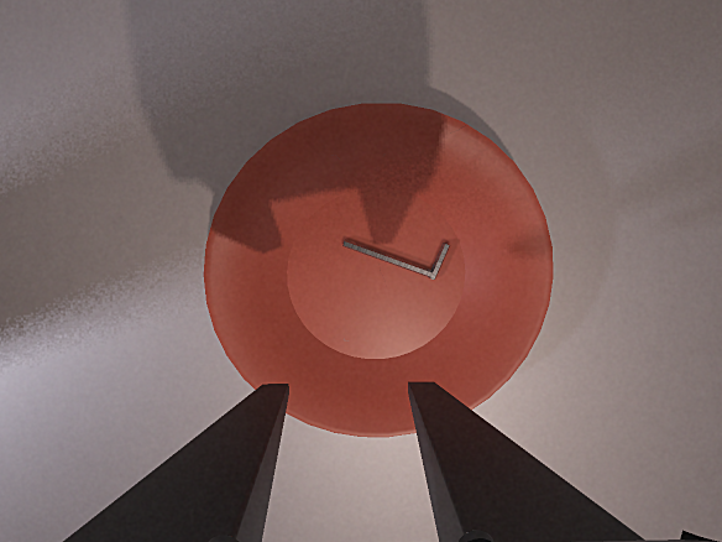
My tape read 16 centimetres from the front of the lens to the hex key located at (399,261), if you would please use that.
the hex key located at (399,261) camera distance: 16 centimetres.
